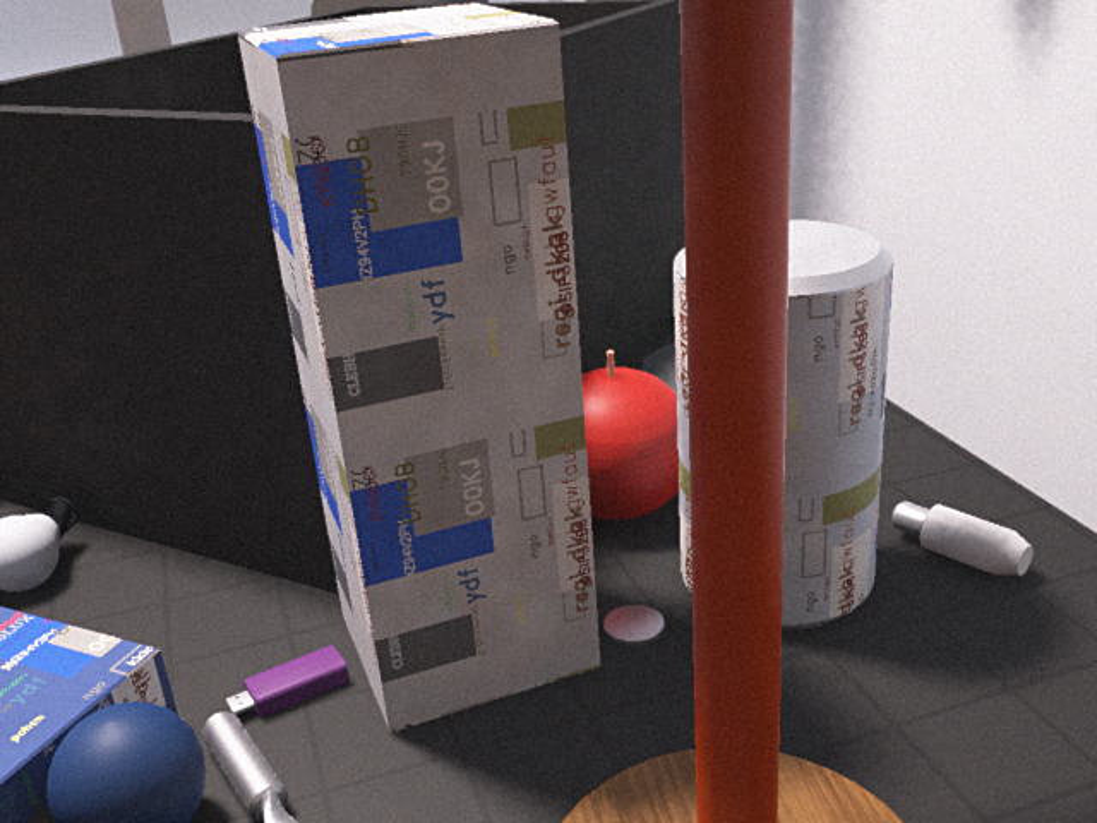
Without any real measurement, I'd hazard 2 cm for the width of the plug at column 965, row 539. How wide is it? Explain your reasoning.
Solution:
Depth ~ 39.3 cm
Opposite edges: (954, 558), (969, 516)
Apparent size = sqrt((969 - 954)**2 + (558 - 516)**2) = 45 px
Focal length ~ 1130 px
True size = depth * apparent size / focal length = 39.3 * 45 / 1130 = 1.6 cm
